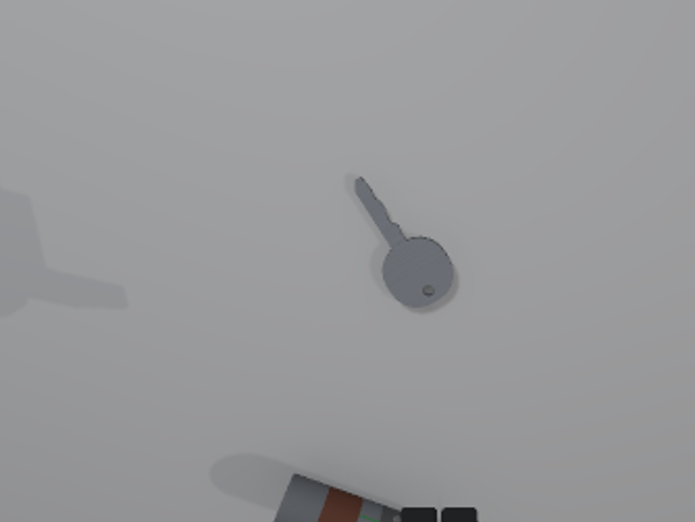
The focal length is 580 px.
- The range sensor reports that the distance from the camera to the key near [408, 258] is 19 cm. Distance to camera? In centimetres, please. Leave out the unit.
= 19
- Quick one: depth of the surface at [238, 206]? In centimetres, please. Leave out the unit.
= 20
